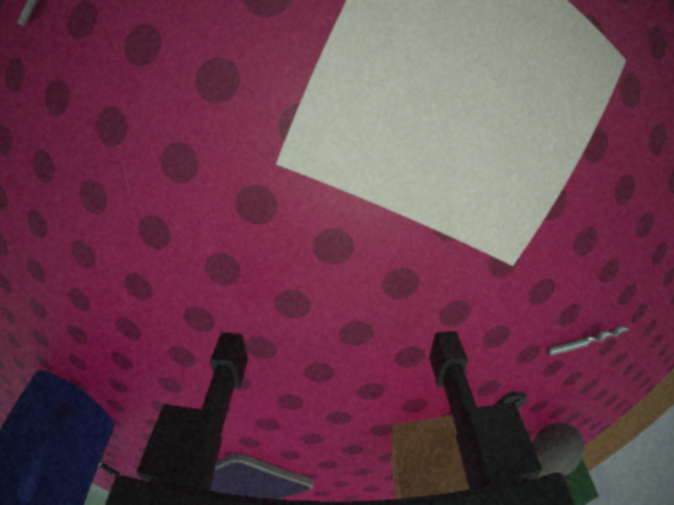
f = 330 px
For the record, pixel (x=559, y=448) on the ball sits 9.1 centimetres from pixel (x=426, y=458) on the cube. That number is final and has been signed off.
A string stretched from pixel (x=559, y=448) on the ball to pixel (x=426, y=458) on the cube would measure 9.1 centimetres.
